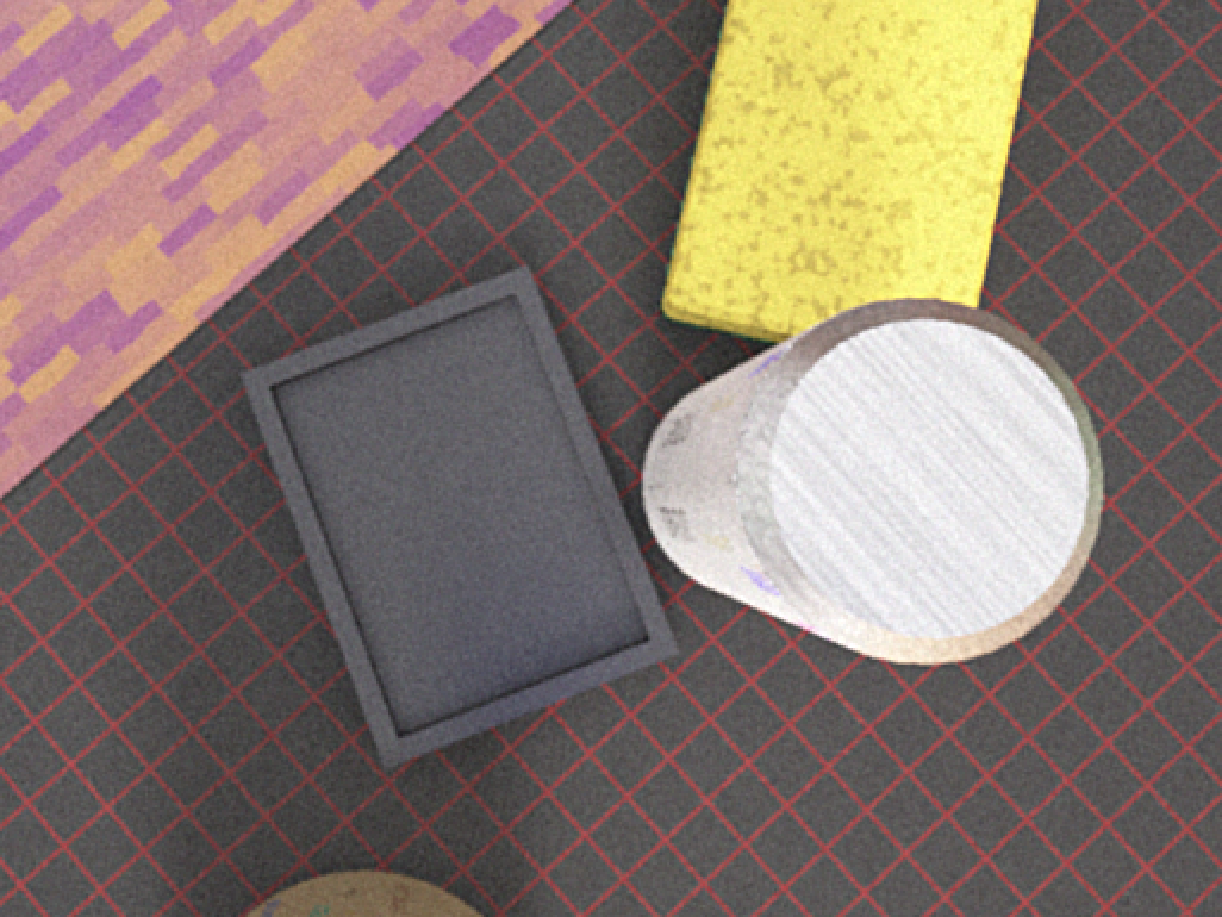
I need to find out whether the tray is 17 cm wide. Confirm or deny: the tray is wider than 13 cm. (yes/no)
No

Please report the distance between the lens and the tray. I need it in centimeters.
About 31 cm

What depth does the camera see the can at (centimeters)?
About 18 cm

